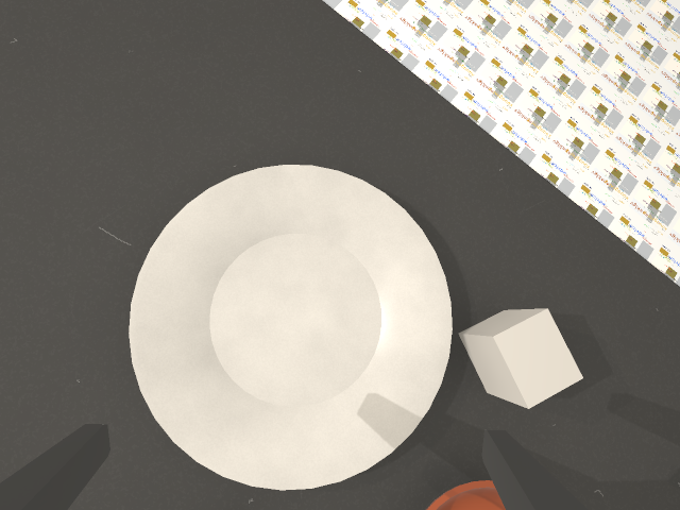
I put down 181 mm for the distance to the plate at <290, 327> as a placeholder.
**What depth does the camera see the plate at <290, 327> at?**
204 mm

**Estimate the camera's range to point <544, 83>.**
1274 mm

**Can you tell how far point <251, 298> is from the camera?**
204 mm

